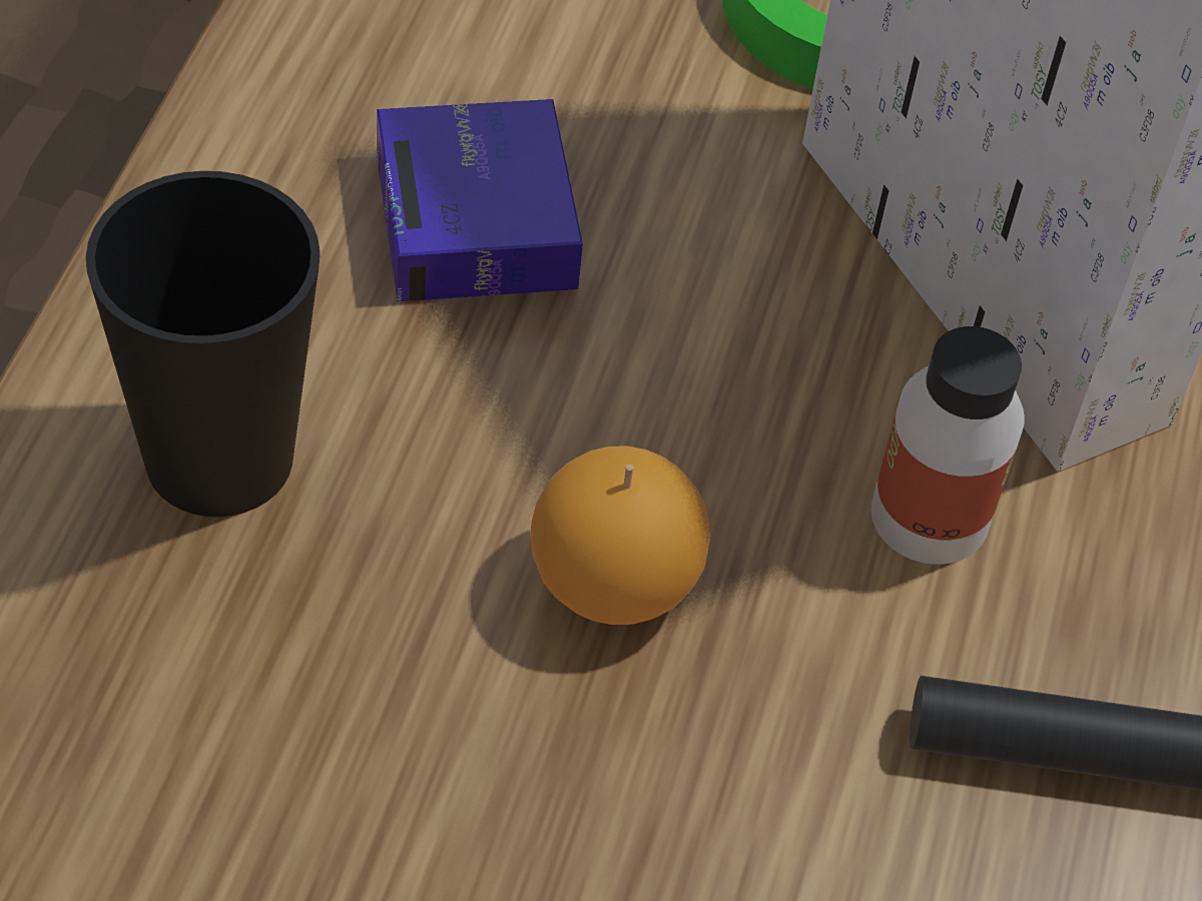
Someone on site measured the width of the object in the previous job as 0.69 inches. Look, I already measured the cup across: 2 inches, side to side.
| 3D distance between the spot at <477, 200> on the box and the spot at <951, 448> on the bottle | 6 inches |
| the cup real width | 2 inches |
